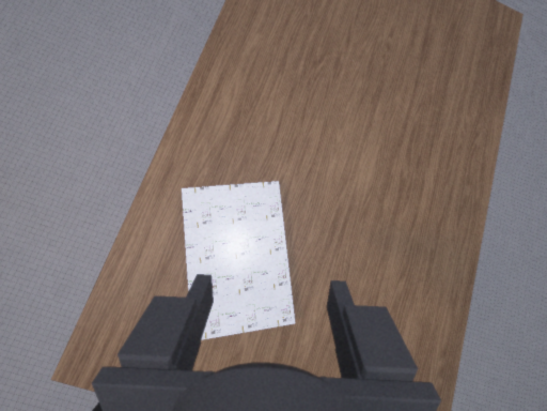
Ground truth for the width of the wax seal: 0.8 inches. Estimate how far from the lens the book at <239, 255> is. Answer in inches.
~15.9 inches.
